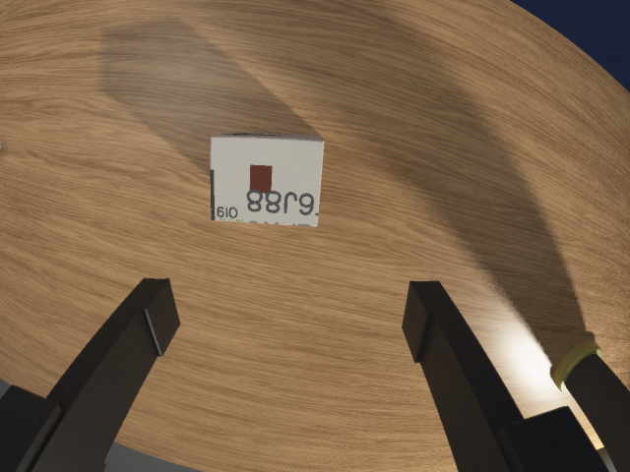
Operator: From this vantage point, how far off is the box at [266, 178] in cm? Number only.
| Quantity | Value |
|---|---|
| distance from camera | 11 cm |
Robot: 11
